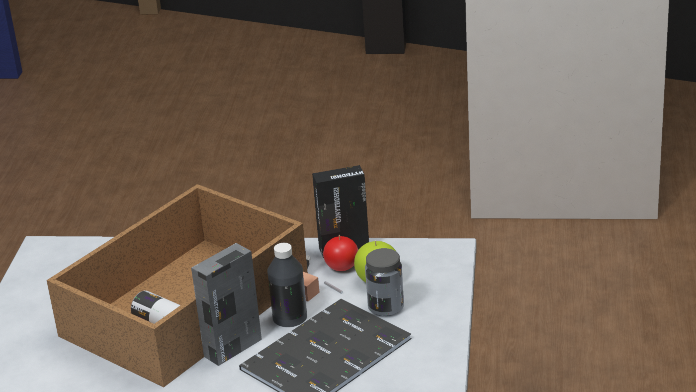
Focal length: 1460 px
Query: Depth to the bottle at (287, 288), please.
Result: Approximately 250 centimetres
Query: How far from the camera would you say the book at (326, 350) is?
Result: Approximately 246 centimetres
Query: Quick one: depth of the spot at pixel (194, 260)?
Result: Approximately 274 centimetres
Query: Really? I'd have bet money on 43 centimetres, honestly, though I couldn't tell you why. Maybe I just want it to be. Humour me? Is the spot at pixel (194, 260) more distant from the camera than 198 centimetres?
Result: Yes
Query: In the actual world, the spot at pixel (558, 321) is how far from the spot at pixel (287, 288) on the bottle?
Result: Approximately 148 centimetres
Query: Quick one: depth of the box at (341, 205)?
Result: Approximately 268 centimetres
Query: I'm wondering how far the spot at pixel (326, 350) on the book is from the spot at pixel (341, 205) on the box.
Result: Approximately 33 centimetres
